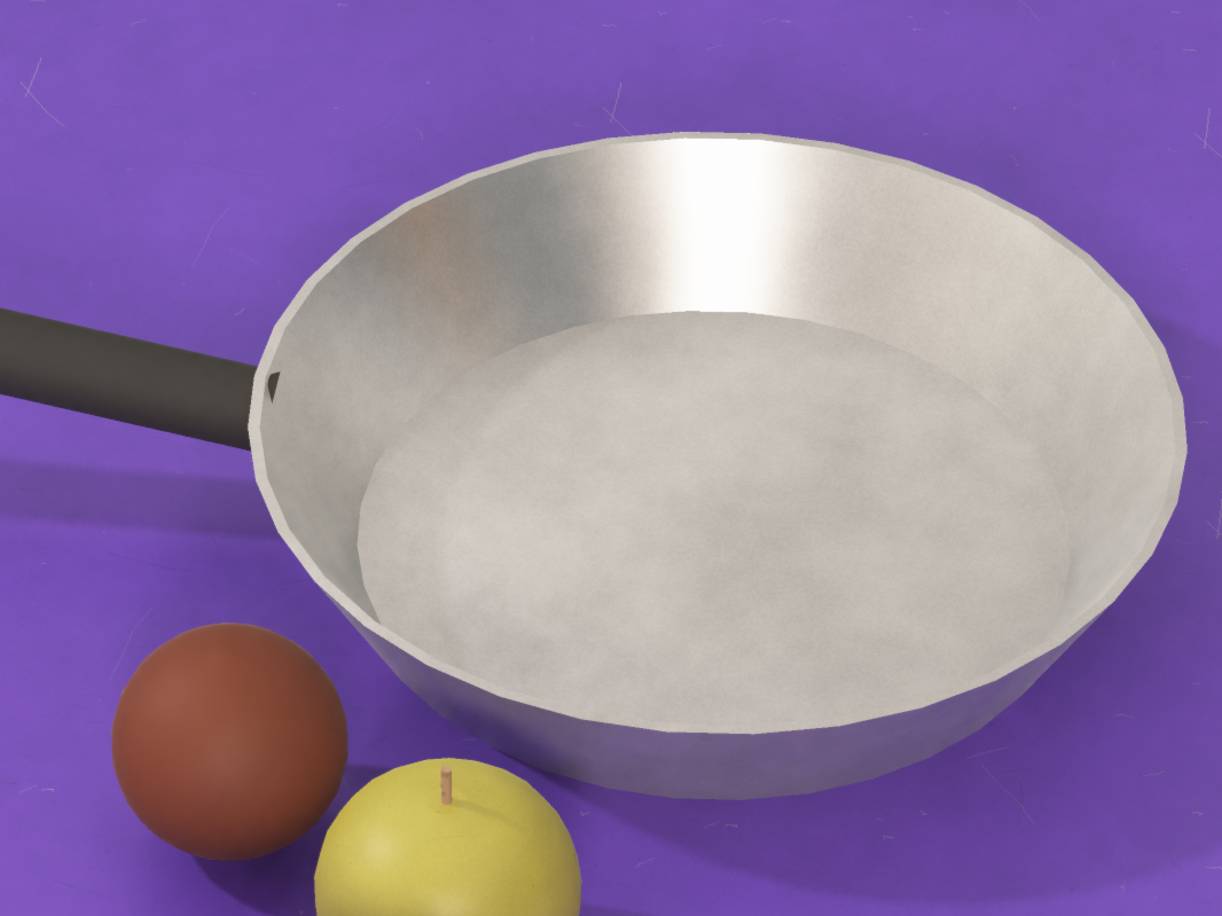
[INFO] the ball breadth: 0.06 meters.
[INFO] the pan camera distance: 1.43 meters.
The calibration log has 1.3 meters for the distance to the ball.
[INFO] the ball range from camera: 1.3 meters.
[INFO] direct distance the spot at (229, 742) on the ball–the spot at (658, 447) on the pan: 0.2 meters.
